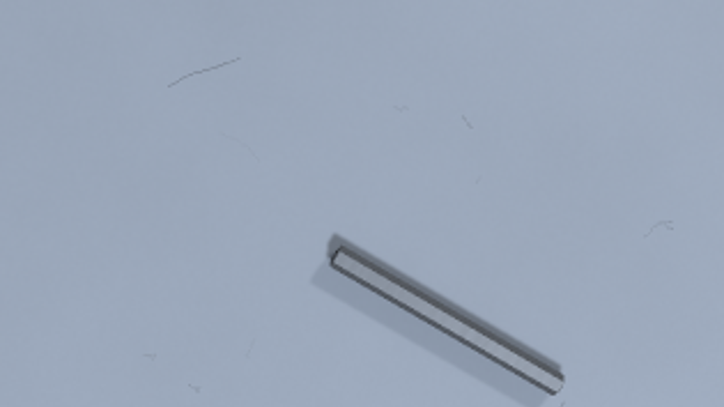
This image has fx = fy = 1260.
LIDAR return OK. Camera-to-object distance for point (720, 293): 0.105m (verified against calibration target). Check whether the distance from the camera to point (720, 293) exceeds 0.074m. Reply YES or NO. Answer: YES
